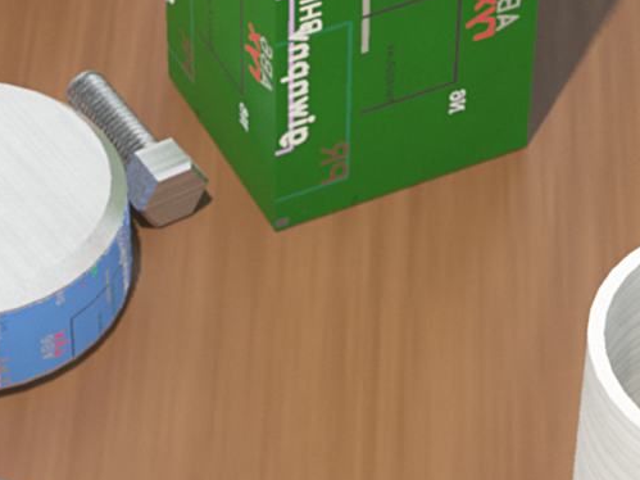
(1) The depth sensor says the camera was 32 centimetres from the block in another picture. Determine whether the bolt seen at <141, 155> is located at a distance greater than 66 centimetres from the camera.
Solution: Yes
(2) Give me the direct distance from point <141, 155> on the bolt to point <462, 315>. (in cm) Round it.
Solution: 9 centimetres
